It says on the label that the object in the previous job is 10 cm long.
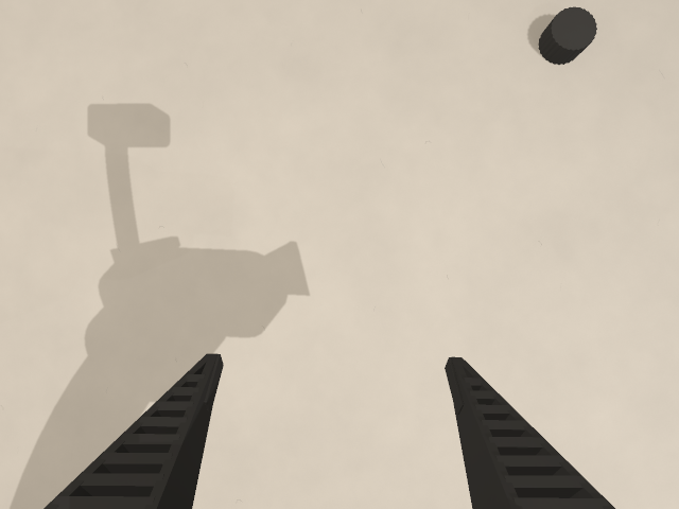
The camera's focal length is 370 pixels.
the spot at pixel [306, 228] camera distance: 30 cm
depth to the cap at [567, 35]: 27 cm
